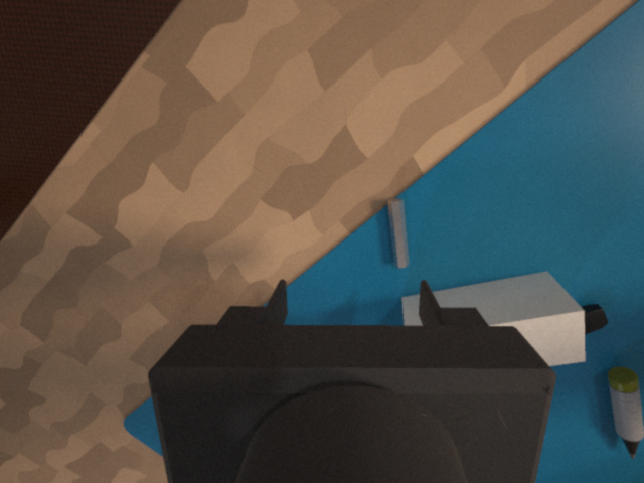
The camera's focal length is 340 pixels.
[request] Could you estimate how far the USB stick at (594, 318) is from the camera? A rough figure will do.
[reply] 0.22m.
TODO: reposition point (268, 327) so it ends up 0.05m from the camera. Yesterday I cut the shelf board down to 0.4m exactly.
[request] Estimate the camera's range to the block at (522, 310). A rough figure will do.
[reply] 0.19m.
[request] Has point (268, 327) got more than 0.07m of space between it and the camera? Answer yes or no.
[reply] Yes.
